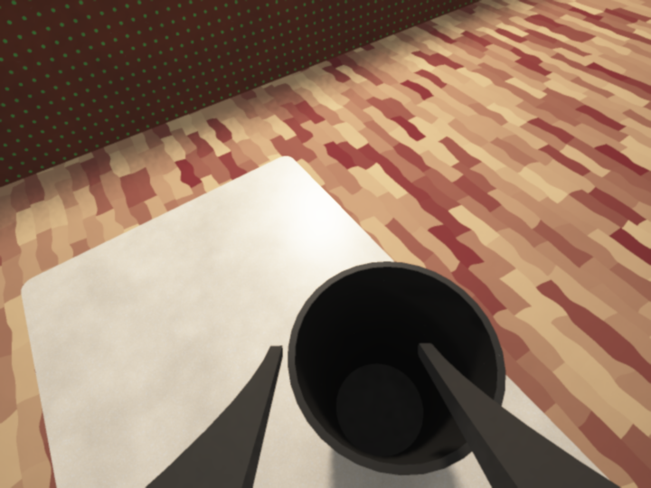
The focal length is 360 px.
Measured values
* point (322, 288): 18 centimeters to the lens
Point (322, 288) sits 18 centimeters from the camera.
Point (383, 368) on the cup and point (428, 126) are 29.4 centimeters apart.
